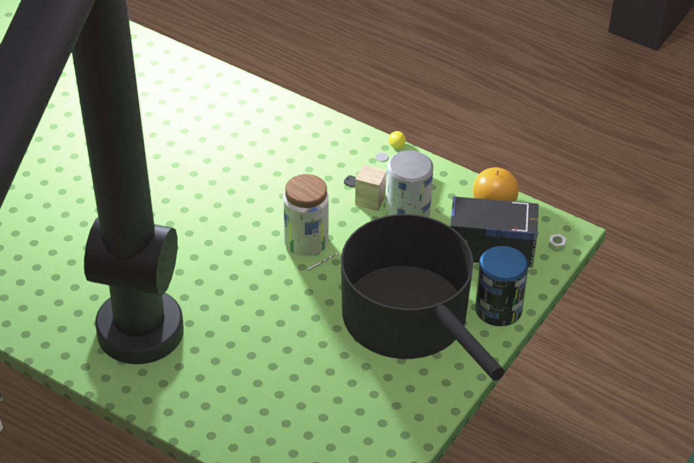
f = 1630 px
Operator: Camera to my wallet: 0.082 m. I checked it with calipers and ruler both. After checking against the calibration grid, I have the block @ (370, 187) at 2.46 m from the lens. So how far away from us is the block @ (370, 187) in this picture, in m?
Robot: 2.46 m
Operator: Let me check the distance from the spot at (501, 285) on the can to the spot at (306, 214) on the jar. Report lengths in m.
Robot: 0.3 m
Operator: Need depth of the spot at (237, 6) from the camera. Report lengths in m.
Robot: 3.82 m
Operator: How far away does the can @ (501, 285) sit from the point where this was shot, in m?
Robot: 2.26 m
